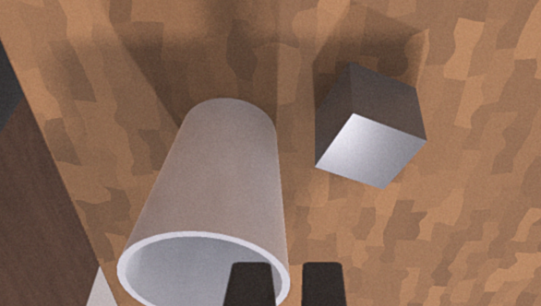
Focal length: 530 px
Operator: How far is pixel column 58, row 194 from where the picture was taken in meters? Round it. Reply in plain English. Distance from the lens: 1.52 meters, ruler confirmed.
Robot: You said it's 1.52 meters.
